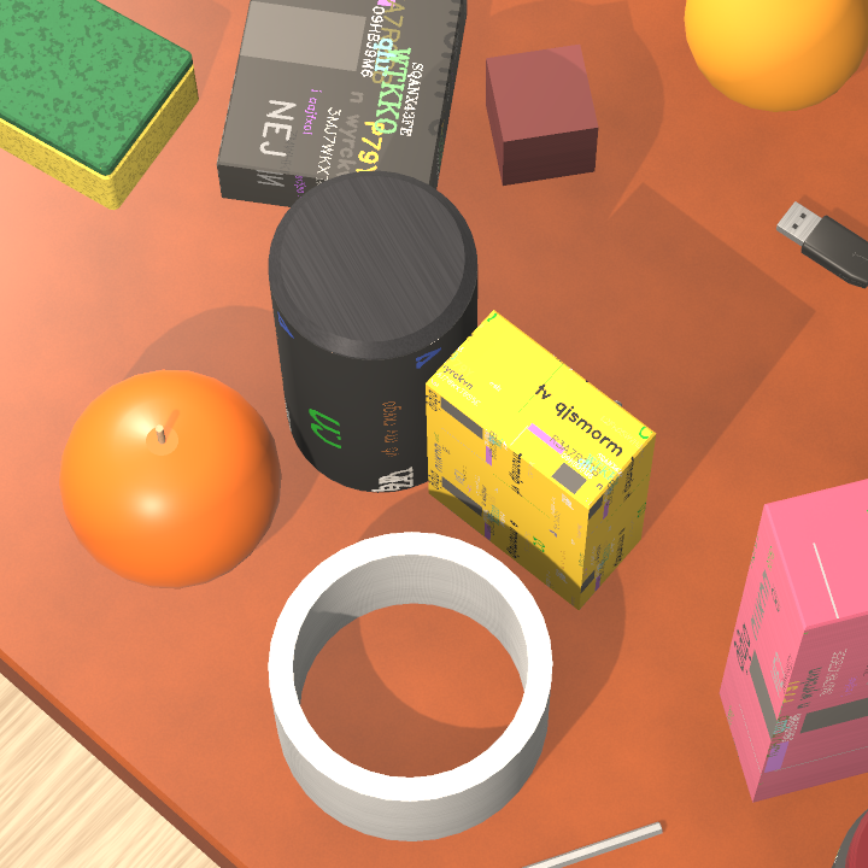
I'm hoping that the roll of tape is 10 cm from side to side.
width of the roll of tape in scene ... 9 cm.
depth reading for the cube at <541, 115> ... 112 cm.
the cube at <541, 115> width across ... 4 cm.
